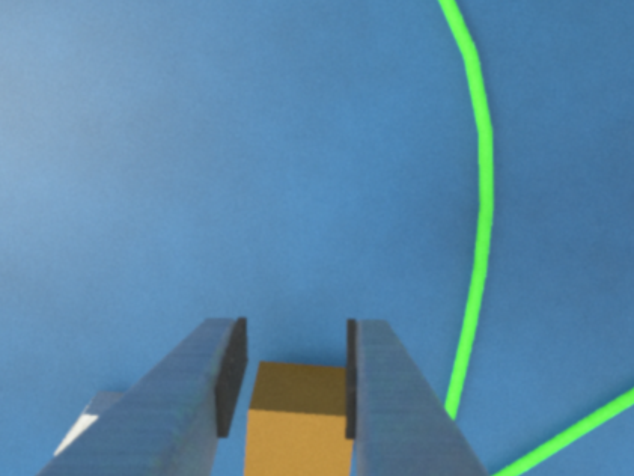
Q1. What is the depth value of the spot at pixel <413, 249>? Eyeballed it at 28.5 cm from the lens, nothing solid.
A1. around 20.5 cm

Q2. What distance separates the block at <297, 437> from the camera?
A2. around 19.2 cm

